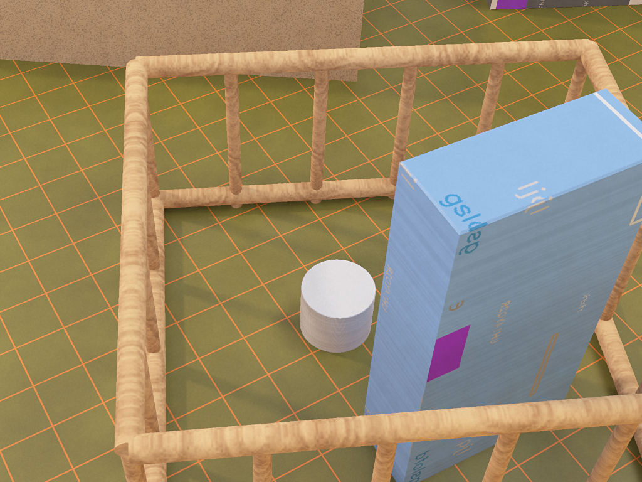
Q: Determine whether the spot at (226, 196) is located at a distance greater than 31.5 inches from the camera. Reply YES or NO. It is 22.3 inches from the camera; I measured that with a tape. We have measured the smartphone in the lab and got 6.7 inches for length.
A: NO
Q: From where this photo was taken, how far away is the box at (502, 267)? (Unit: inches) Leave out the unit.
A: 13.7
